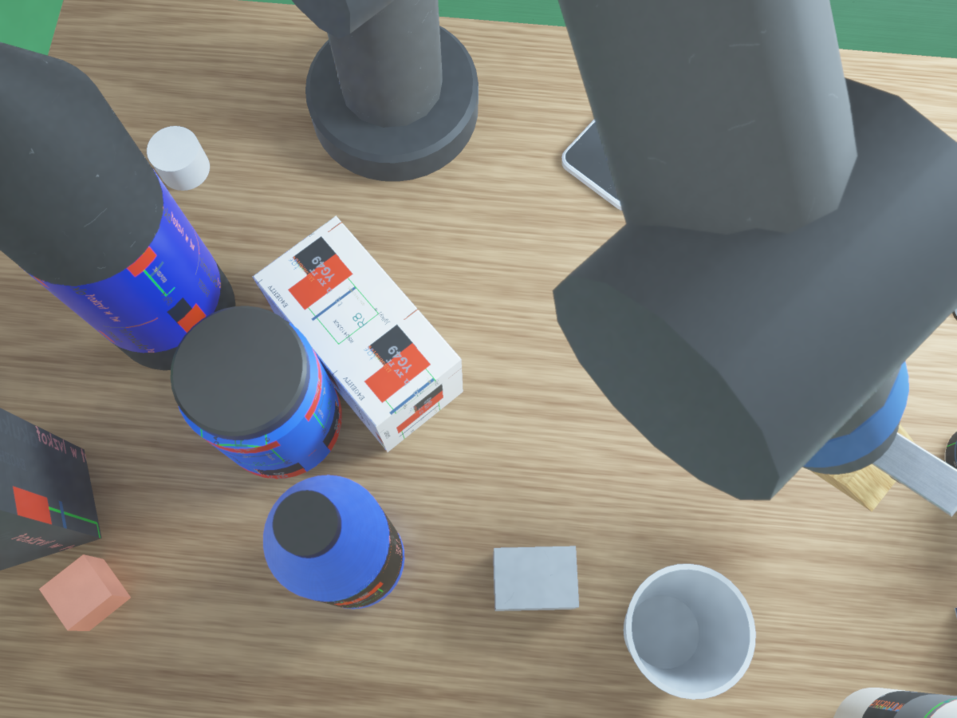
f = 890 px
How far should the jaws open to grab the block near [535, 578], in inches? 2 inches.
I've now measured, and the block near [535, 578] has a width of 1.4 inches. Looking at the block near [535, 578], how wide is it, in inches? 1.4 inches.
